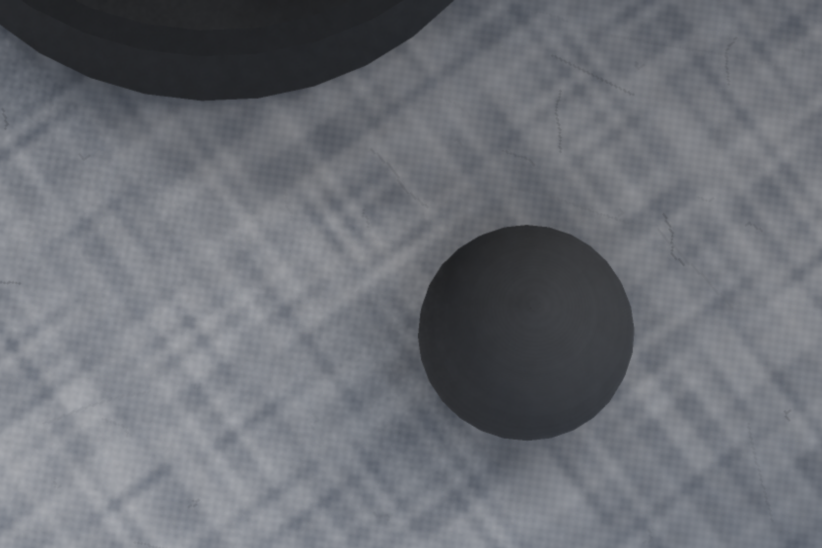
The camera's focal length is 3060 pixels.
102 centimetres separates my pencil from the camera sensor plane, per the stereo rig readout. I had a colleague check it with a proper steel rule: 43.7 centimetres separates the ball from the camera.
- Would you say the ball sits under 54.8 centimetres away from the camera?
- yes
